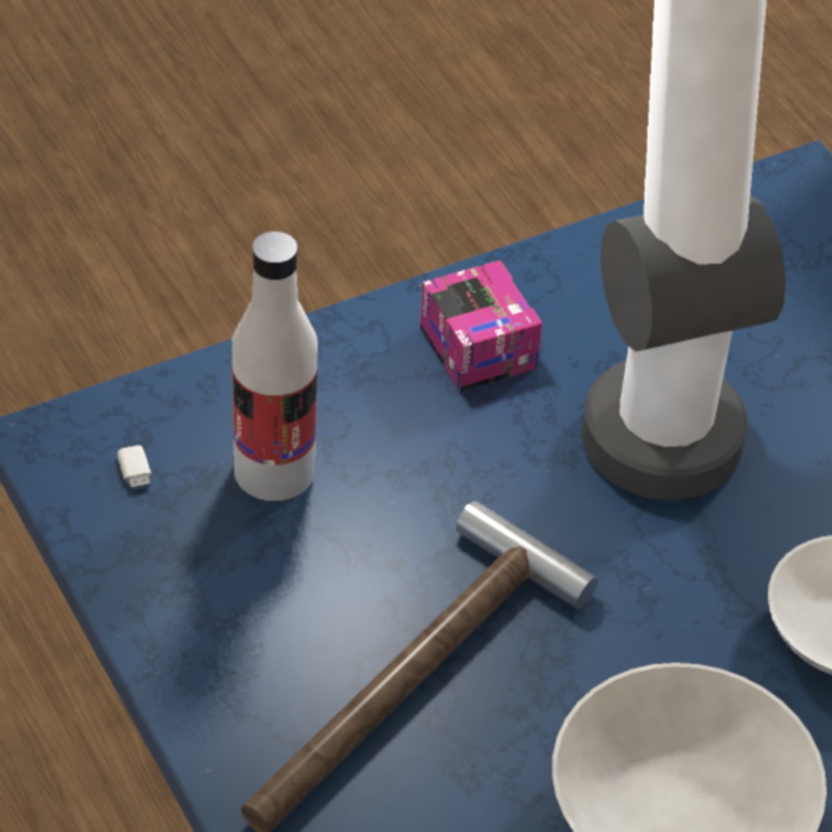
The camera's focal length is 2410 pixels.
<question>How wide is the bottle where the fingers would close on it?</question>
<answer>6 centimetres</answer>
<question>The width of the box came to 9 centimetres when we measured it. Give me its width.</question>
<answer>9 centimetres</answer>
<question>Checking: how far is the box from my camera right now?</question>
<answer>190 centimetres</answer>
